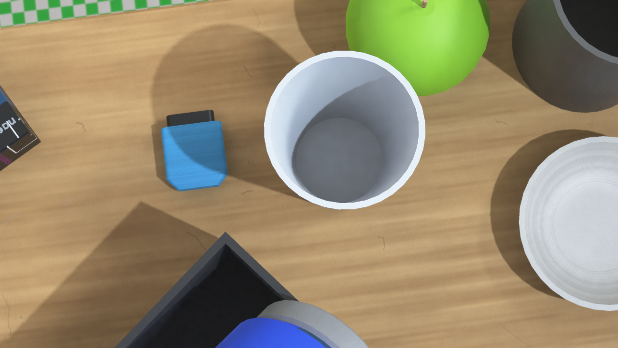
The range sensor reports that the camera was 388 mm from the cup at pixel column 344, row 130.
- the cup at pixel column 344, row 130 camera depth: 388 mm
